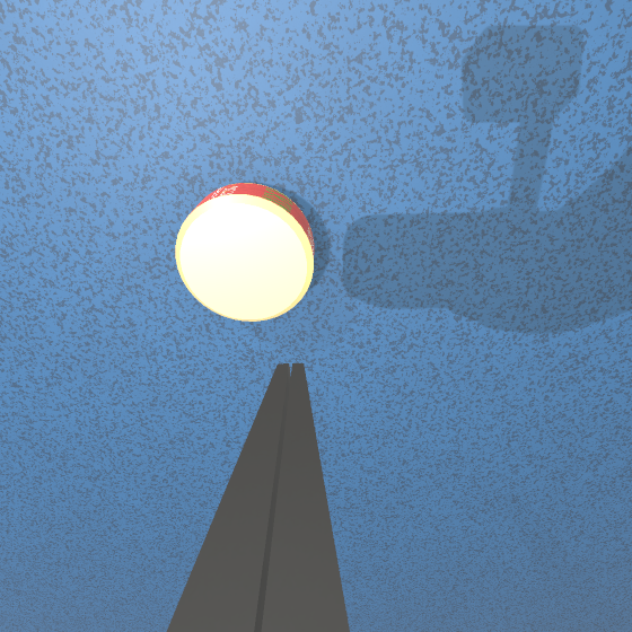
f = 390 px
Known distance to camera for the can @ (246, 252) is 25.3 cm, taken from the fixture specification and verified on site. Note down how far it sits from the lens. The stated value is 25.3 cm.
